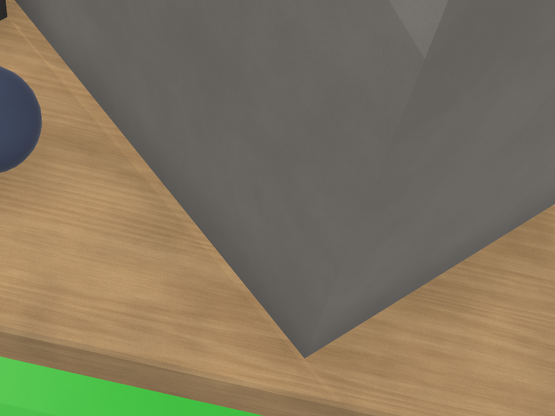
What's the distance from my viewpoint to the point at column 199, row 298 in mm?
427 millimetres
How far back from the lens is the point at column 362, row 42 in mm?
286 millimetres
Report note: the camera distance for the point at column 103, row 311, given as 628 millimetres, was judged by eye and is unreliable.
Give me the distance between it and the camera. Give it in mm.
414 millimetres
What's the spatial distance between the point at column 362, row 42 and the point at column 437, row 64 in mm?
27 millimetres
